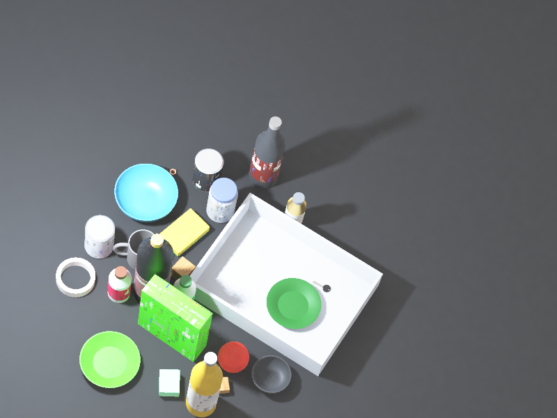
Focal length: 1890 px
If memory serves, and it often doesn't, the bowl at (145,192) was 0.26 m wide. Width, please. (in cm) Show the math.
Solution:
Distance ~ 485.3 cm
Opposite edges: (114, 192), (177, 192)
Size in the image = 177 - 114 = 63 px
Physical size = distance * size in the image / focal length = 485.3 * 63 / 1890 = 16.2 cm
